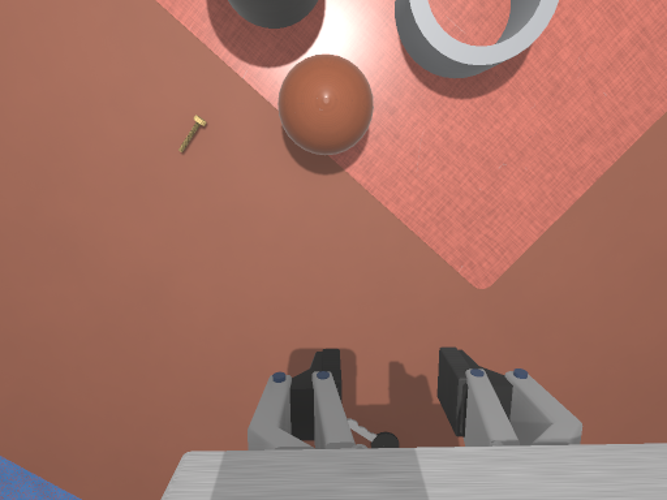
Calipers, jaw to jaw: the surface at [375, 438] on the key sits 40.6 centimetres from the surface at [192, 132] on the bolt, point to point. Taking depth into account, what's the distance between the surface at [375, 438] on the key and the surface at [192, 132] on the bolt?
40.6 centimetres

